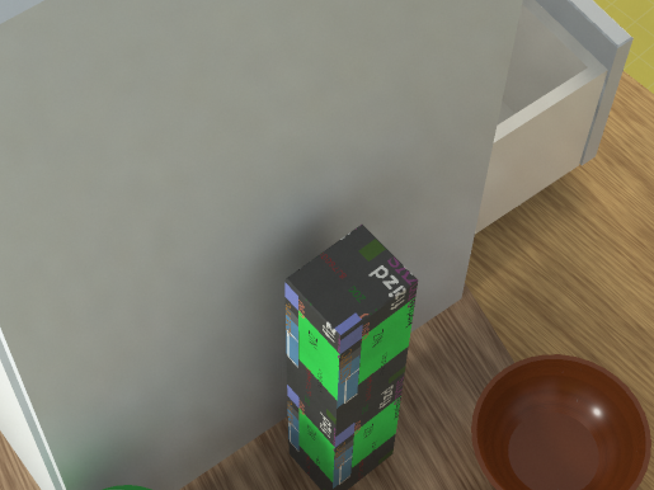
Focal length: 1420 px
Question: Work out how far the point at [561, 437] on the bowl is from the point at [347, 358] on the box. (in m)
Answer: That's roughly 0.221 m.

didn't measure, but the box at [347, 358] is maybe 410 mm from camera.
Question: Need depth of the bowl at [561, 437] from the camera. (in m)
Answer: 0.82 m or so.

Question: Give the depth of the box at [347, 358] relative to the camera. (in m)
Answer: Estimated at 0.649 m.

